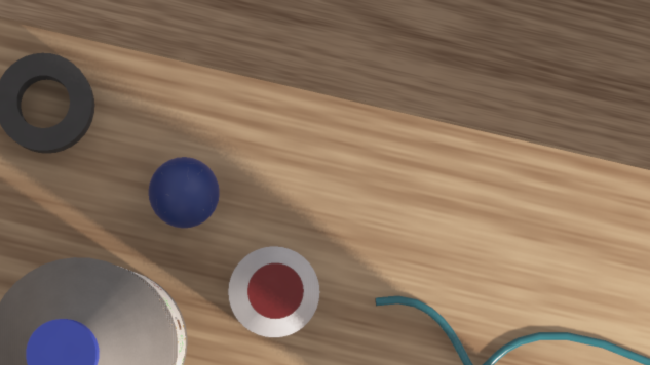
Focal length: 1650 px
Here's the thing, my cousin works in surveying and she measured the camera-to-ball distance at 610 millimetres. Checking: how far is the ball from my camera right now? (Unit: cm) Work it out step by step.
Distance = 61.0 cm (given)
No estimate is needed, so the answer is 61.0 cm.
